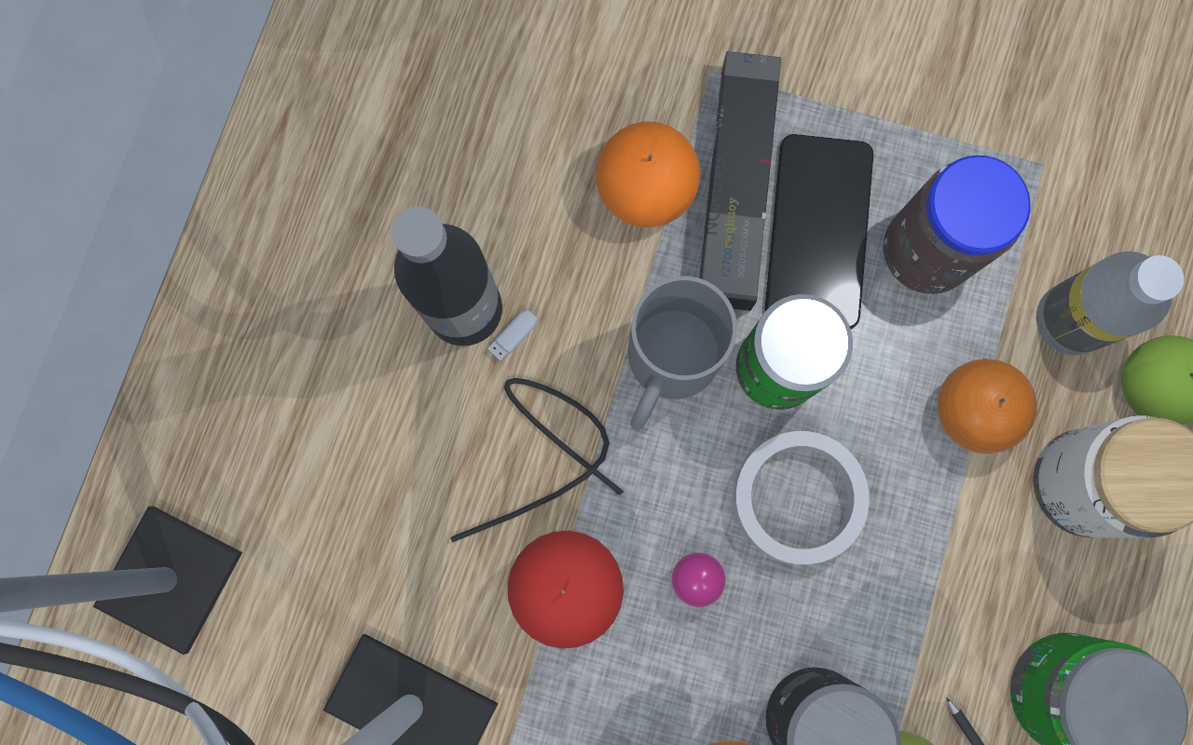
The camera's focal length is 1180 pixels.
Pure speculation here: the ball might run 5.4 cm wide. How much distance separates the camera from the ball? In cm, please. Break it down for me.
Physical size ≈ 3.9 cm
Edges: (671, 579), (725, 579)
Apparent size = 725 − 671 = 54 px
Depth = focal length × physical size ÷ apparent size = 1180 × 3.9 ÷ 54 = 85.2 cm
